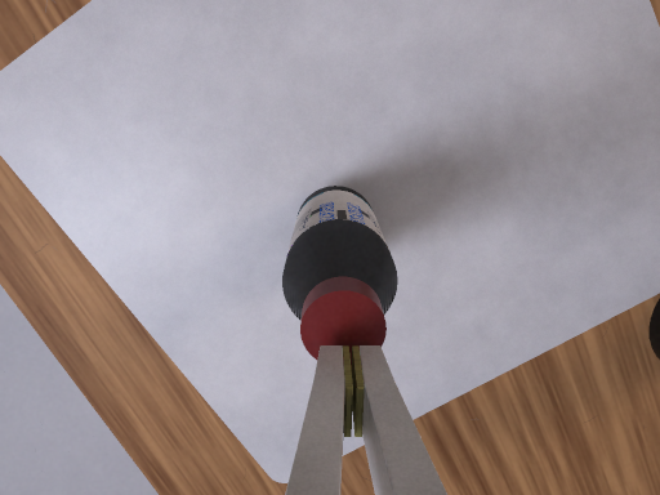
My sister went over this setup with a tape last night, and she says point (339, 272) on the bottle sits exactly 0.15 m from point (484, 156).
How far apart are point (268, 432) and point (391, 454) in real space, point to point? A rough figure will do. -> around 0.25 m
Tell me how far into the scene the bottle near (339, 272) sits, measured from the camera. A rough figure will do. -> around 0.17 m
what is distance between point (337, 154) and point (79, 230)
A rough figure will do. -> around 0.16 m
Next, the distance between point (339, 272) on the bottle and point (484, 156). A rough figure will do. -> 0.15 m
